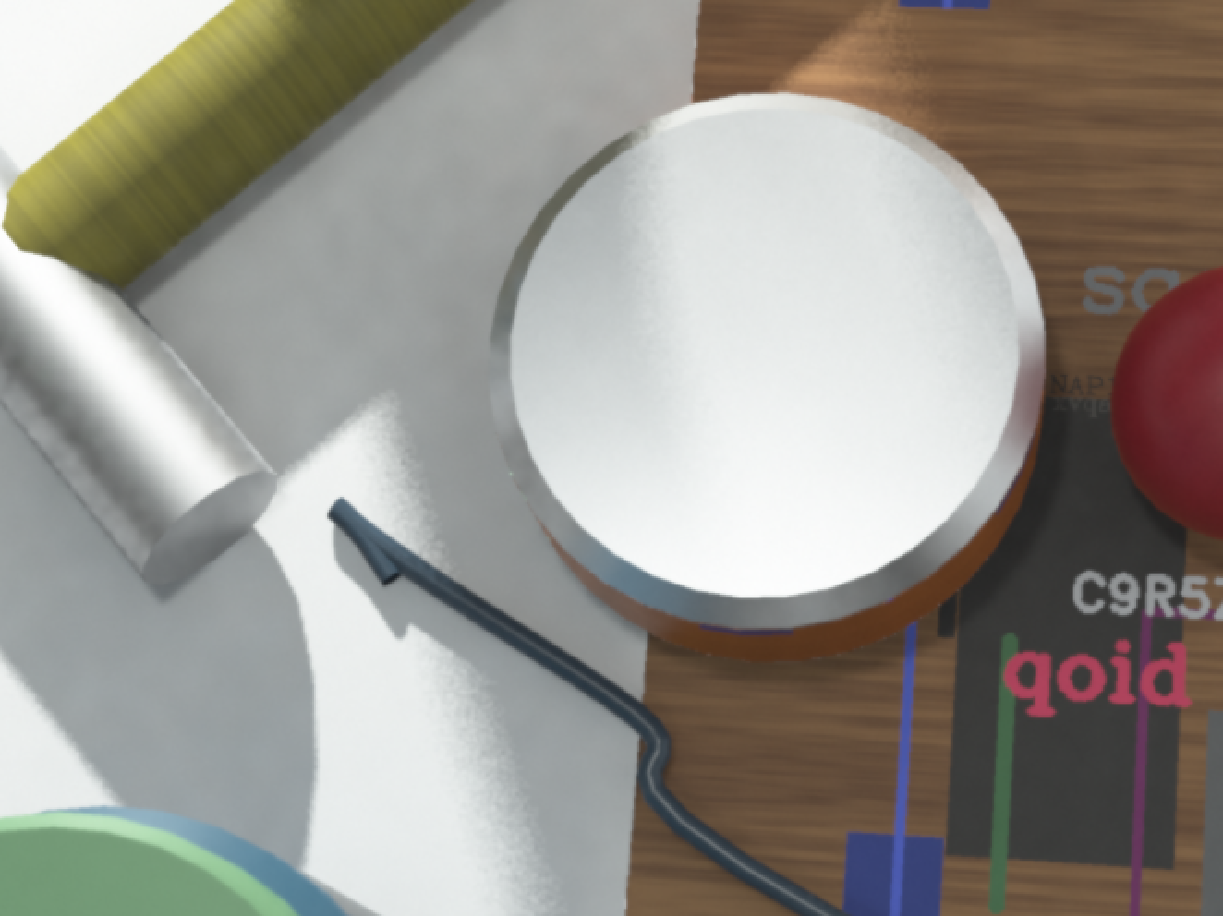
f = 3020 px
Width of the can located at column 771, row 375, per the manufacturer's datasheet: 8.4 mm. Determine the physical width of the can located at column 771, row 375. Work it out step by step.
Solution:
8.4 mm can't be right, so I'll go by the picture.
Depth ≈ 45.7 cm
Endpoints: (490, 378), (1044, 378)
Apparent size = 1044 − 490 = 554 px
Physical size = depth × apparent size ÷ focal length = 45.7 × 554 ÷ 3020 = 8.4 cm
